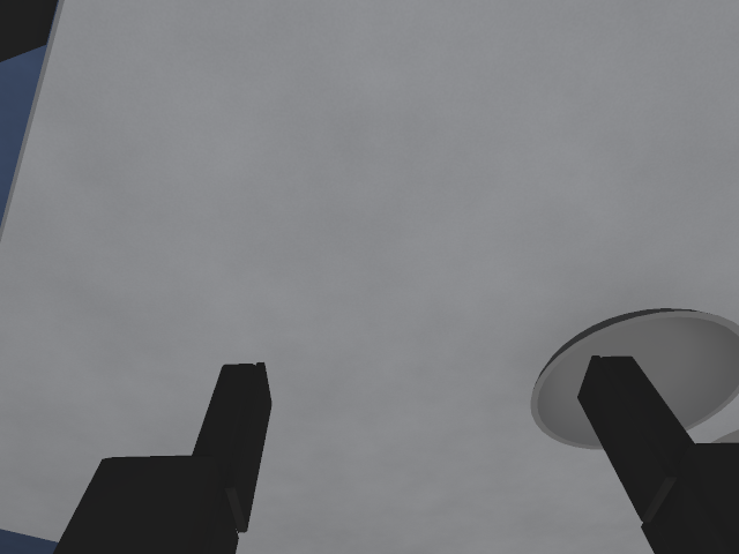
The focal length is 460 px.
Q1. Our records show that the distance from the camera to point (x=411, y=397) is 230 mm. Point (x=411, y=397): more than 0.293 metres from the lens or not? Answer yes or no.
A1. No

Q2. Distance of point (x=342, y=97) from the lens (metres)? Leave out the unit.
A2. 0.141

